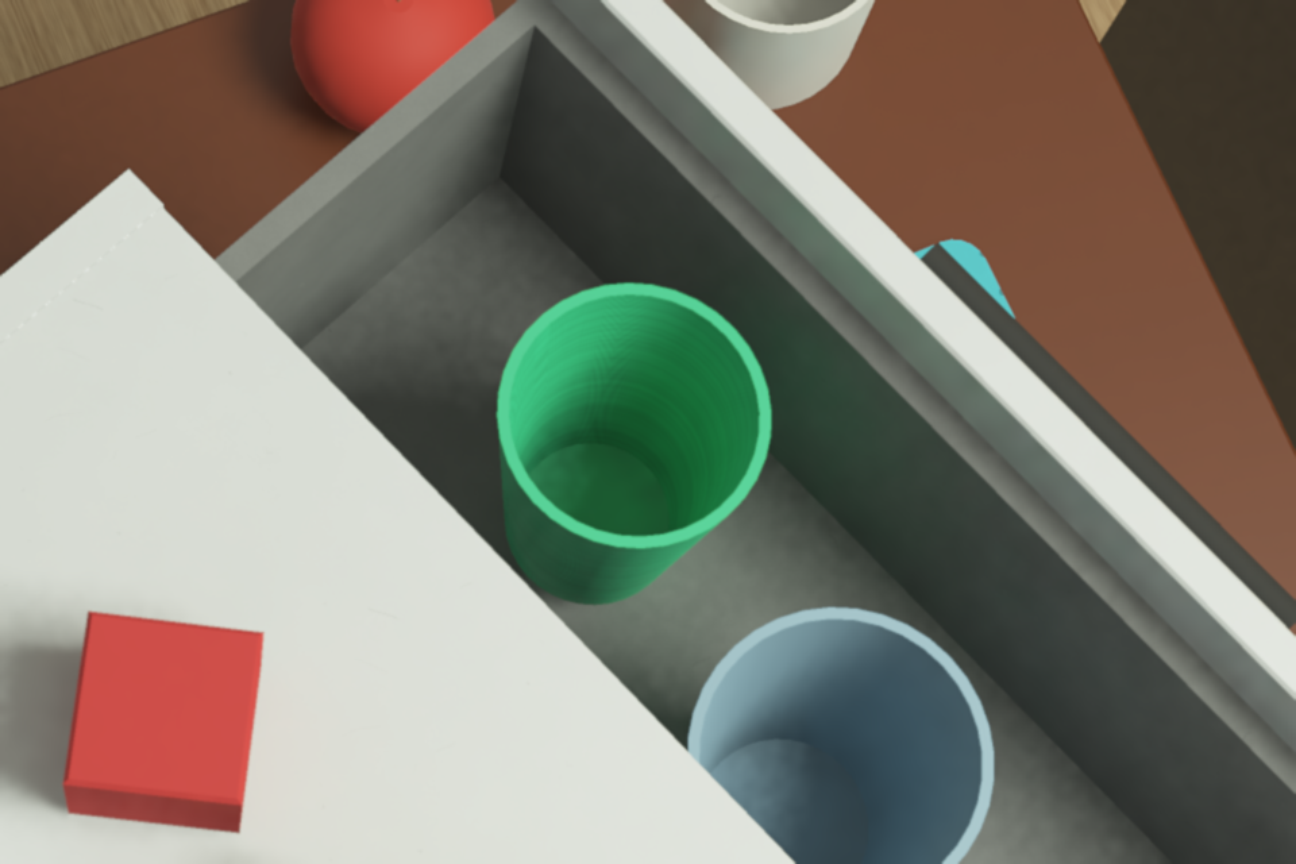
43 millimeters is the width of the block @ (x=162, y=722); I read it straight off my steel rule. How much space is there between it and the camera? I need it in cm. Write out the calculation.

Real size ≈ 4.3 cm (from the question)
Endpoints: (73, 711), (251, 733)
Size in pixels = √((251 - 73)² + (733 - 711)²) = 179 px
Focal length ≈ 3660 px
Depth = focal length · real size / size in pixels = 3660 · 4.3 / 179 = 87.9 cm
